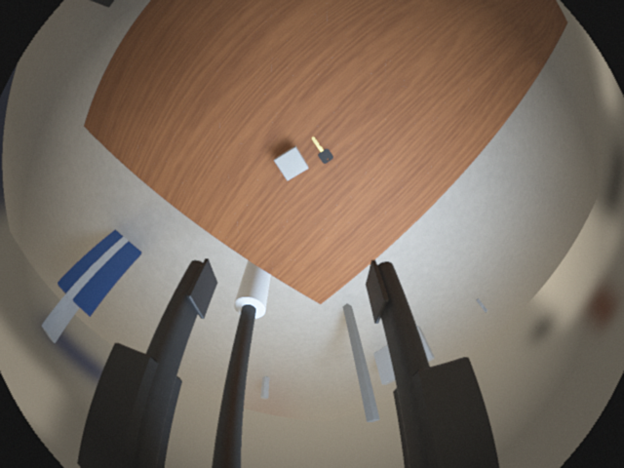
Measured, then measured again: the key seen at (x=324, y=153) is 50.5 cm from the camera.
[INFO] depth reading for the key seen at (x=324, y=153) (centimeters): 50.5
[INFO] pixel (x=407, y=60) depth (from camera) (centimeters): 38.7
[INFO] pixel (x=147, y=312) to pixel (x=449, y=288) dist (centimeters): 418.8
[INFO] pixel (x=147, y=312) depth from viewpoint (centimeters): 226.3
